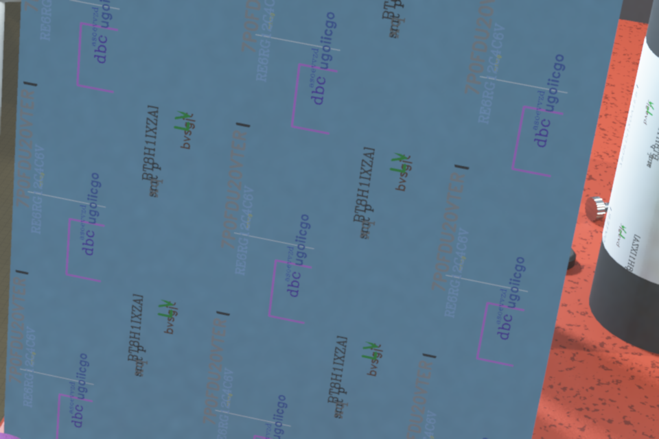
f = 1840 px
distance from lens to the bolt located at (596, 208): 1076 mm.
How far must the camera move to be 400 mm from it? Going by the figure you gave, it's 676 mm.
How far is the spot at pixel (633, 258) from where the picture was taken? The depth is 947 mm.
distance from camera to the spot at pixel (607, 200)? 1109 mm from the camera.
